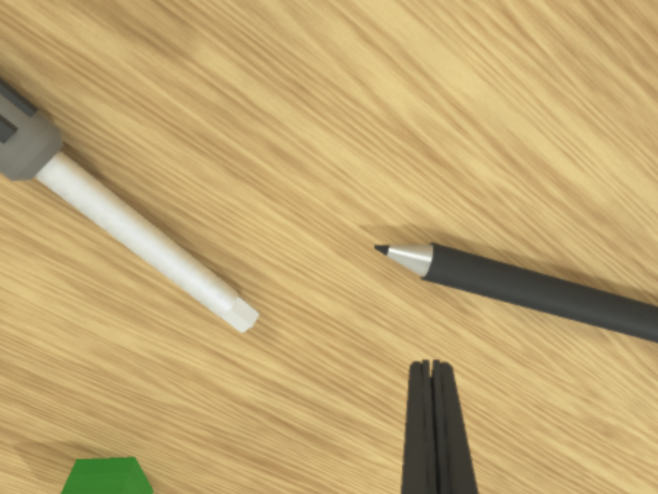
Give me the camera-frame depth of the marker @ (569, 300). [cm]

19.7

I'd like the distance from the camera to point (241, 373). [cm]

24.5

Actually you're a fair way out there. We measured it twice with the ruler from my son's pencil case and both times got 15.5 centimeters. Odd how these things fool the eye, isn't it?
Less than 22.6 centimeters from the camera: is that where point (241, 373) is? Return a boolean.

True

